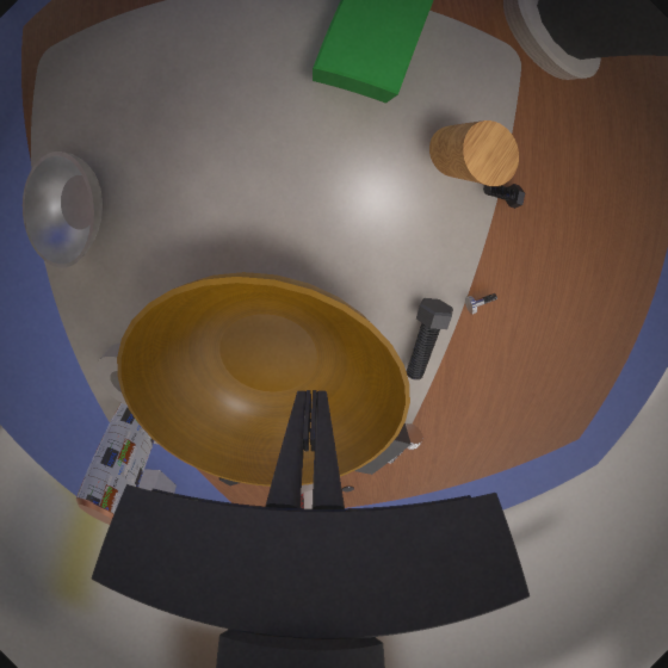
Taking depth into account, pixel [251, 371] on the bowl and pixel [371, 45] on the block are 24cm apart.
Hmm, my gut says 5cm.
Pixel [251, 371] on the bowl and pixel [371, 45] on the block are 24cm apart.
